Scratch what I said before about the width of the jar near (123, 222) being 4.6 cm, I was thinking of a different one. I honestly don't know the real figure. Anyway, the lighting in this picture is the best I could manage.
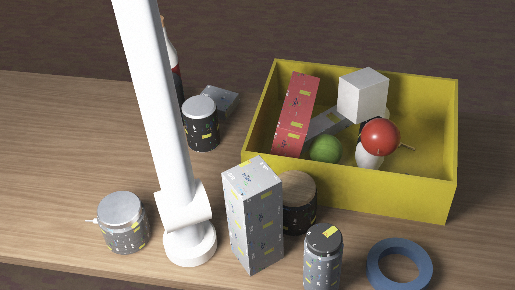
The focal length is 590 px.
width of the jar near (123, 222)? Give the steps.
Depth ~ 107.7 cm
Edge pixels: (100, 230), (146, 215)
Apparent span = sqrt((146 - 100)**2 + (230 - 215)**2) = 48 px
Physical span = depth * apparent span / focal length = 107.7 * 48 / 590 = 8.8 cm
